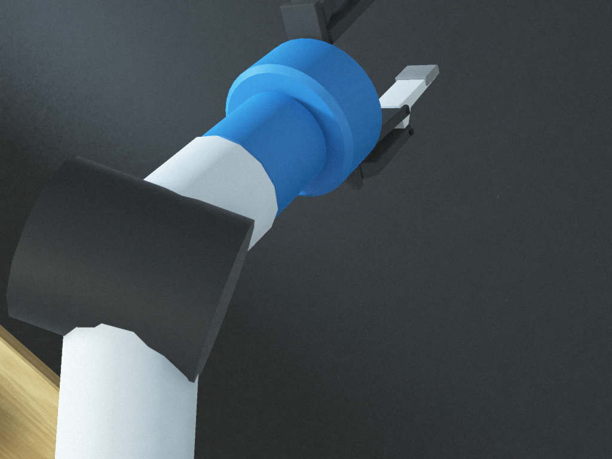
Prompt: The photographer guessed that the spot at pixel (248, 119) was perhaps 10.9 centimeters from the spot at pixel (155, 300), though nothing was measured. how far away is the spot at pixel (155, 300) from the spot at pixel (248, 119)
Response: 12 centimeters

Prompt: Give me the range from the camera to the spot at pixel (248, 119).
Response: 40.6 centimeters

